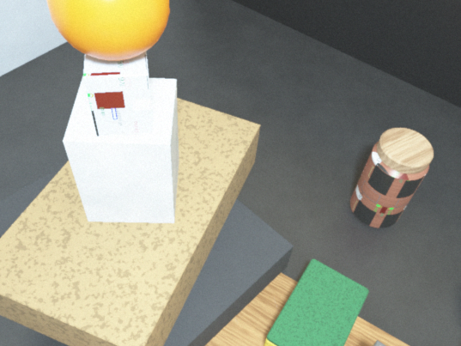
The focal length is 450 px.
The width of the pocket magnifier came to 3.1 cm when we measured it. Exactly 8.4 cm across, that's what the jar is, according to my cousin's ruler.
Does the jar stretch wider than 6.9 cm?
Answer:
Yes
